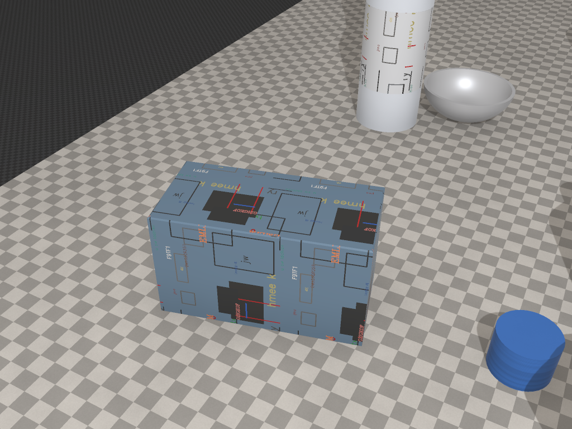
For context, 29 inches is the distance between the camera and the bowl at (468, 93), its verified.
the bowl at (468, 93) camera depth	29 inches
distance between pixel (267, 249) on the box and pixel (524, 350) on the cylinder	6.9 inches
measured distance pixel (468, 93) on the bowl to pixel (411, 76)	5 inches
